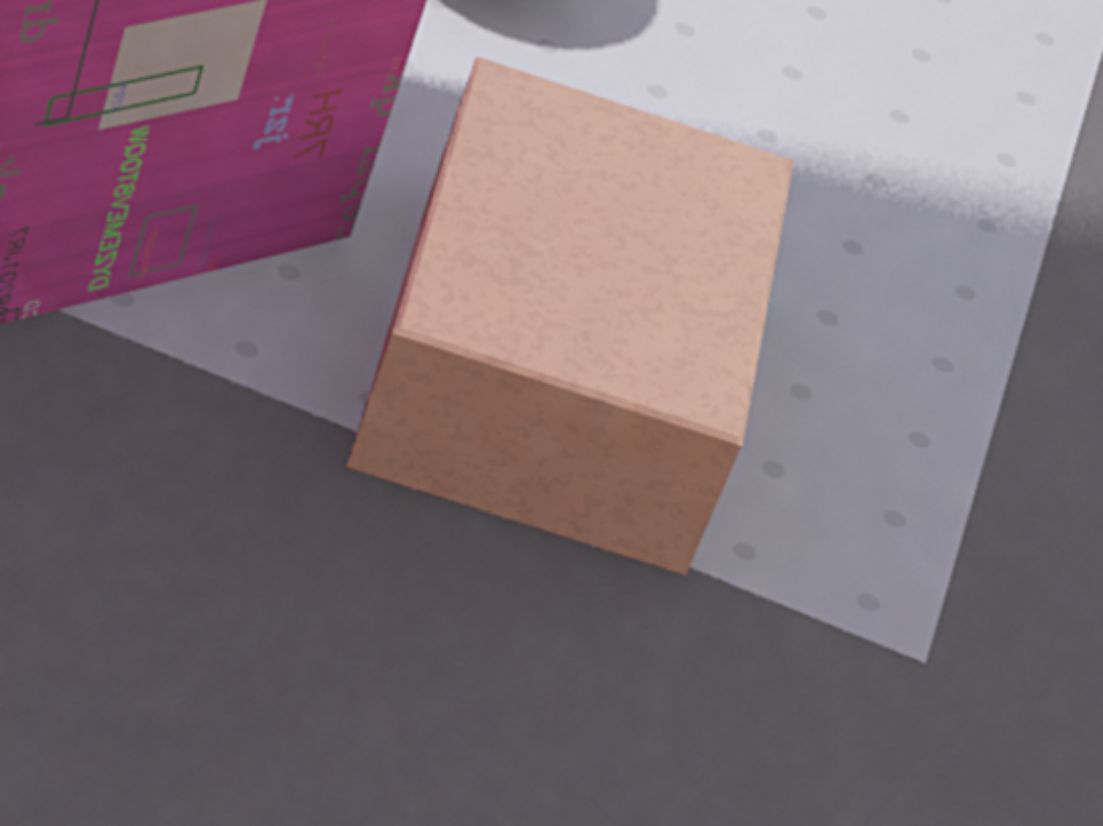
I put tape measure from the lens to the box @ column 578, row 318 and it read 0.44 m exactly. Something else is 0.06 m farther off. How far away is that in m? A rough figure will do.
0.5

